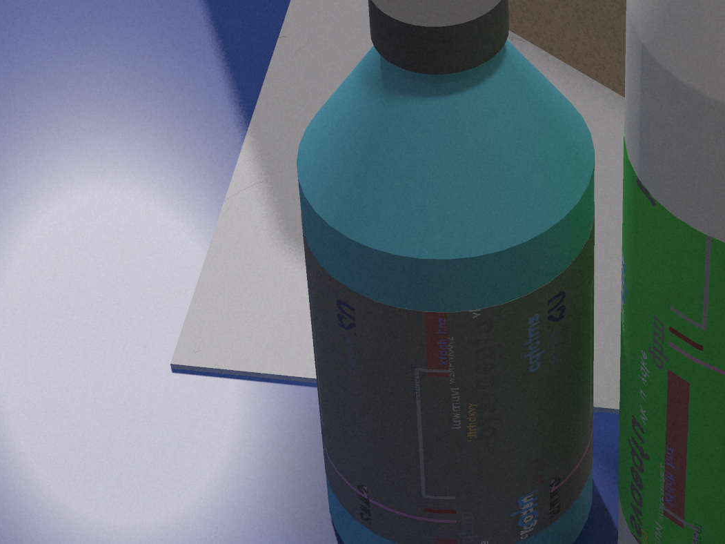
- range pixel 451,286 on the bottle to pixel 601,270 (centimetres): 15.8
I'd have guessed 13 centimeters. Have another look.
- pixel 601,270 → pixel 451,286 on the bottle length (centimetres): 15.8
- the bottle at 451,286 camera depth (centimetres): 60.6
